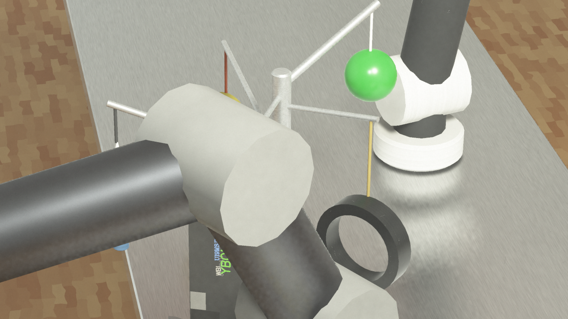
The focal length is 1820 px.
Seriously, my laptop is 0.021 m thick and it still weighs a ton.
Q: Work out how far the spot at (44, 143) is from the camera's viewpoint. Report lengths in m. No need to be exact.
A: It's about 3.6 m away.
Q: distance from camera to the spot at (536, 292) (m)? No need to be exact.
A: Around 1.9 m.
